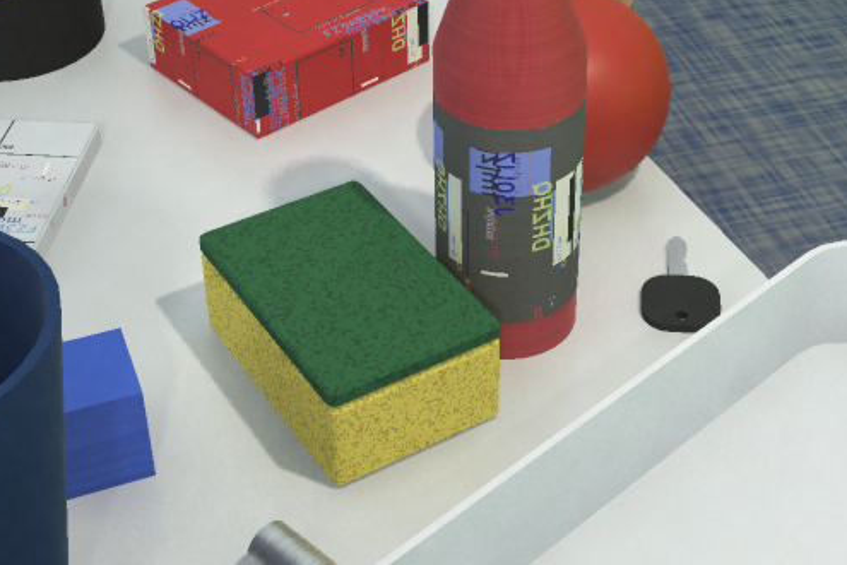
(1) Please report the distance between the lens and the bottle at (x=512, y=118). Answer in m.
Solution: 0.447
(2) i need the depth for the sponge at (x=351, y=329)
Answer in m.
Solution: 0.451
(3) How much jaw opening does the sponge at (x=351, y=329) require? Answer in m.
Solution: 0.065
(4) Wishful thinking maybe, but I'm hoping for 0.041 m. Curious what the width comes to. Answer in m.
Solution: 0.065
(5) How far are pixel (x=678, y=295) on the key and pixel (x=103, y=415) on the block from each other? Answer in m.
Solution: 0.19
